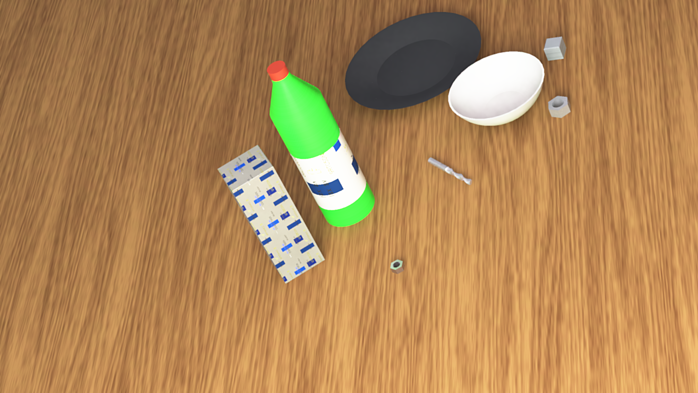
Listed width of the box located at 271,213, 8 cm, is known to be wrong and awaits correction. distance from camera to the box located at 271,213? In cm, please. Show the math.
True size ≈ 7.5 cm
Endpoints: (250, 226), (292, 202)
Apparent size = √((292 - 250)² + (226 - 202)²) = 48 px
Focal length ≈ 1840 px
Distance = focal length × true size / apparent size = 1840 × 7.5 / 48 = 287.5 cm
